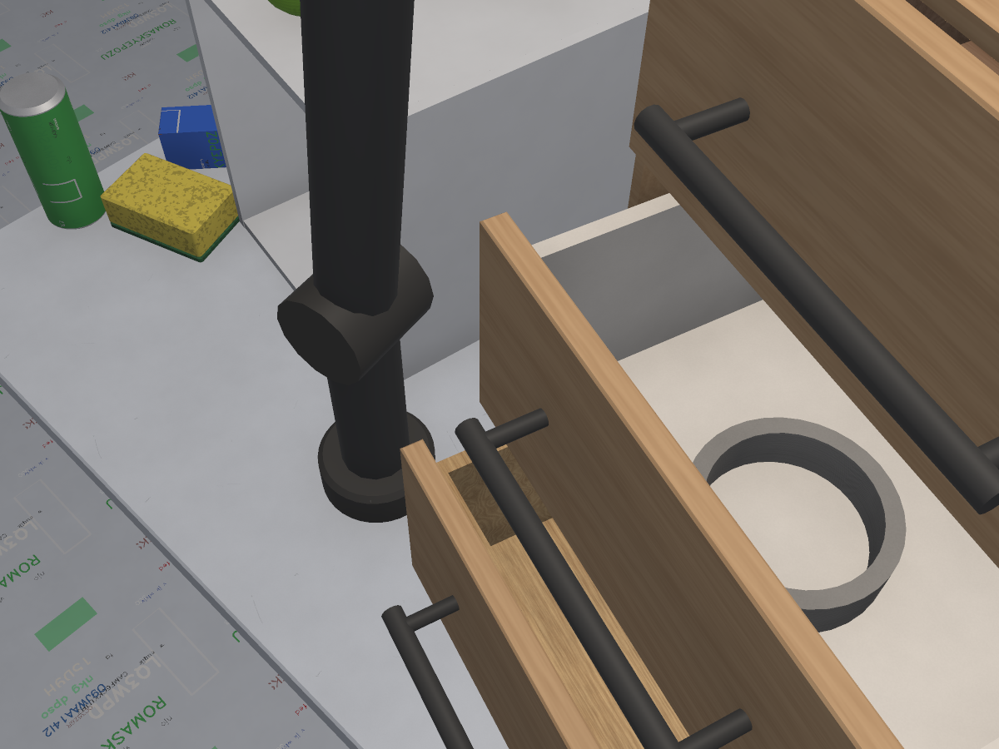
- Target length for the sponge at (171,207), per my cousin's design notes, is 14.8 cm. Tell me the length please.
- Around 10.6 cm.
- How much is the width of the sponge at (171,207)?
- Around 7.2 cm.
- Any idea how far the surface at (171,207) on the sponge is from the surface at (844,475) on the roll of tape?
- Around 64.4 cm.
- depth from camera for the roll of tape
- Around 48.5 cm.
